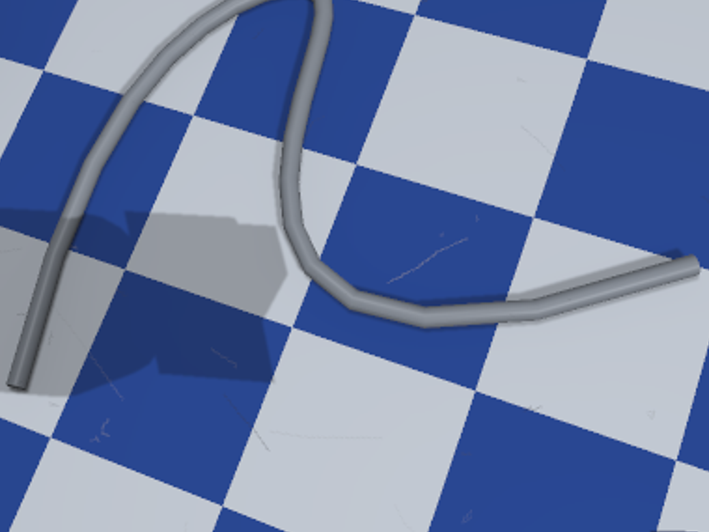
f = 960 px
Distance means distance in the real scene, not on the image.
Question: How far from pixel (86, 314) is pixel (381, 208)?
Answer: 8.8 cm.

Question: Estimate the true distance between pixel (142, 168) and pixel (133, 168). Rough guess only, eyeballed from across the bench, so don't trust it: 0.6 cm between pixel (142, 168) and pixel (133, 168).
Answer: 0.3 cm.

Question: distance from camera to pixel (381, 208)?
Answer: 27.2 cm.

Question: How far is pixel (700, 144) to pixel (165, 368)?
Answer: 15.8 cm.

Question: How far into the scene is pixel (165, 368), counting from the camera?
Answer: 25.8 cm.

